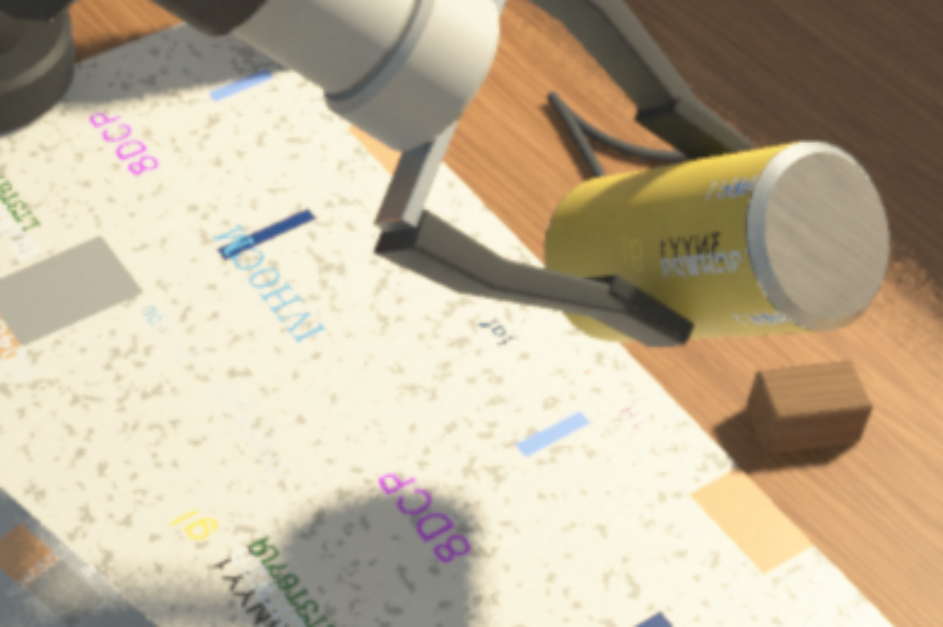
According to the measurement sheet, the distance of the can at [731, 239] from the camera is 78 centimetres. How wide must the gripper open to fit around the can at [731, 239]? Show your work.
Distance from the camera ≈ 78.0 cm (as stated)
Opposite edges: (711, 160), (721, 336)
Span in pixels = √((721 - 711)² + (336 - 160)²) = 176 px
Focal length ≈ 1840 px
Physical span = distance from the camera × span in pixels / focal length = 78.0 × 176 / 1840 = 7.5 cm
